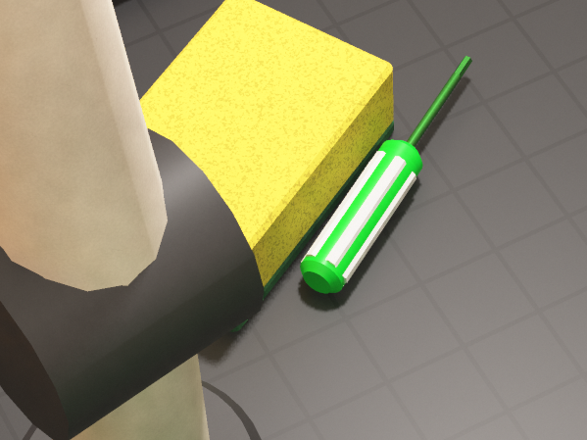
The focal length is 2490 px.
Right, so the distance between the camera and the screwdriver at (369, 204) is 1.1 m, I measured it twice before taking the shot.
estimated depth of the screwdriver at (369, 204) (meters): 1.1
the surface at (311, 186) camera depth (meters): 1.089
